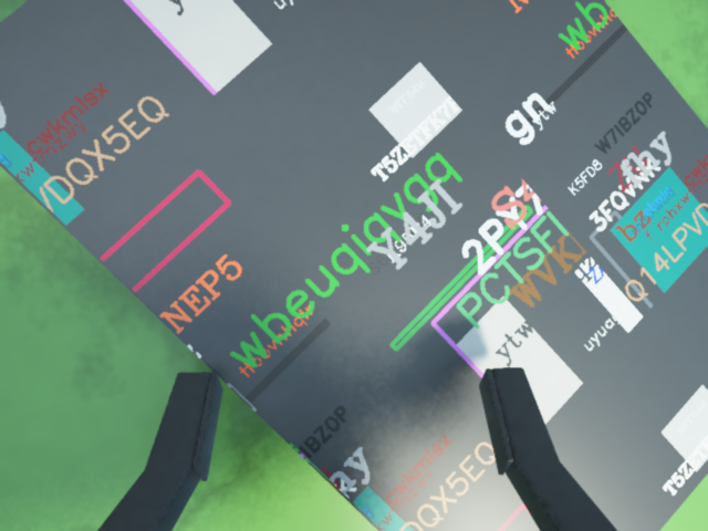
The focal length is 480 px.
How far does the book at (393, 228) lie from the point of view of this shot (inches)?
Around 5.5 inches.
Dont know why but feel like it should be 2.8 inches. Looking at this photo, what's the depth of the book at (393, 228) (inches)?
Its depth is about 5.5 inches.
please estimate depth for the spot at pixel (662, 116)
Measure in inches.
It's roughly 6 inches from the lens.
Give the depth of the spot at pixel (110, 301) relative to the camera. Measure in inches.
It's about 5.8 inches away.
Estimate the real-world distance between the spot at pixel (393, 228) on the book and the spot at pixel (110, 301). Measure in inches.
Approximately 3.5 inches.
